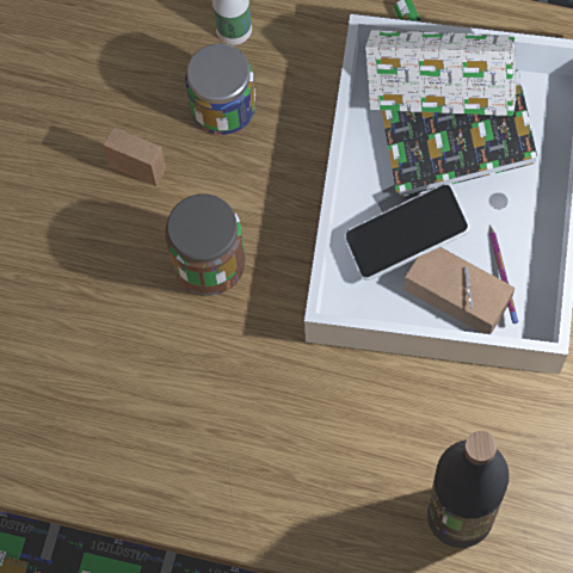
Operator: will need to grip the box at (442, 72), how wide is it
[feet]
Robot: 0.3
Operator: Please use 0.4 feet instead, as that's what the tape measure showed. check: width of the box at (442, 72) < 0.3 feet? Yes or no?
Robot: No.
